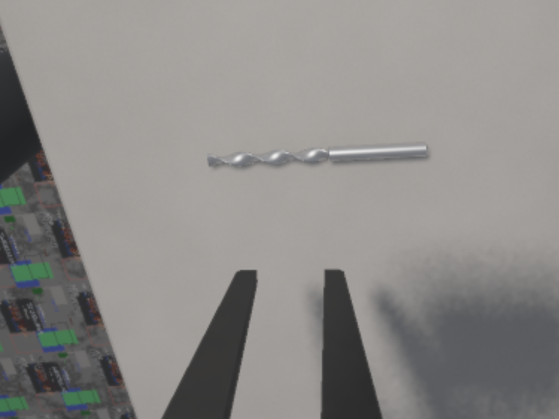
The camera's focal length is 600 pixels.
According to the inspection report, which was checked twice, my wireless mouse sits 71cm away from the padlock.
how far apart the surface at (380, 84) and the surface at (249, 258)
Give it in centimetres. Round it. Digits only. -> 7
